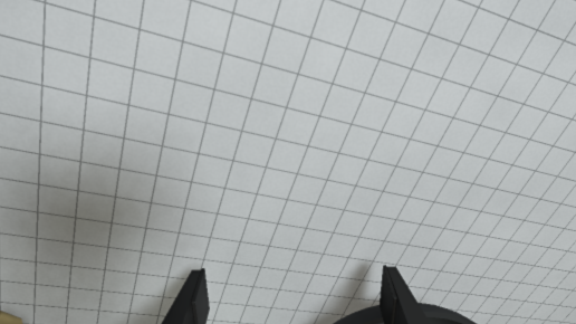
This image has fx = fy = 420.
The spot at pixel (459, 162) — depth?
approximately 14.3 cm

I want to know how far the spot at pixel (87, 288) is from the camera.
approximately 15 cm

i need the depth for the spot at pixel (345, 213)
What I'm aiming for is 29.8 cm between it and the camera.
approximately 14.8 cm

